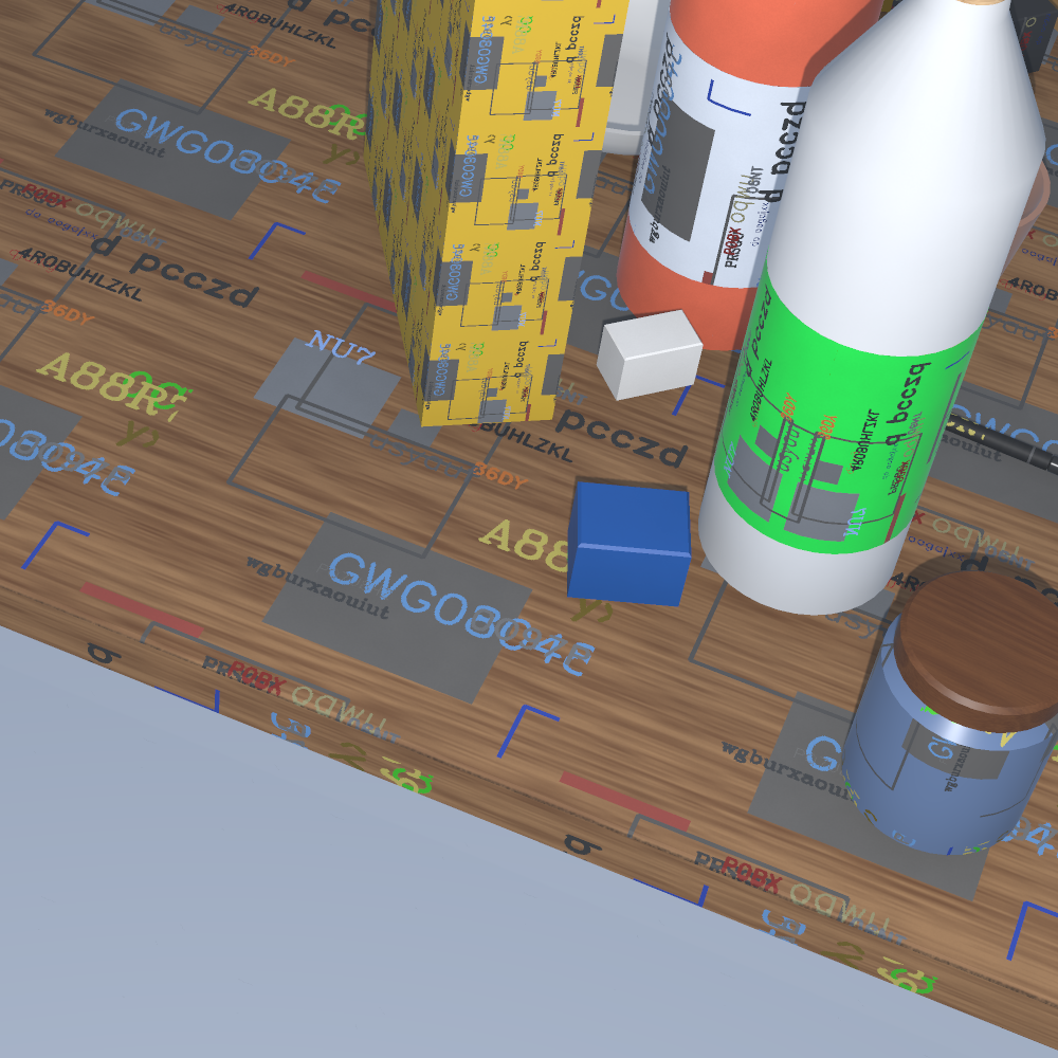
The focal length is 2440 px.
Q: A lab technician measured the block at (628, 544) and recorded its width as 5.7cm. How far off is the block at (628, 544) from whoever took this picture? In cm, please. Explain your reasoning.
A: True size ≈ 5.7 cm (as stated)
Opposite edges: (568, 538), (690, 549)
Apparent size = √((690 - 568)² + (549 - 538)²) = 122 px
Distance = focal length · true size / apparent size = 2440 · 5.7 / 122 = 114.0 cm
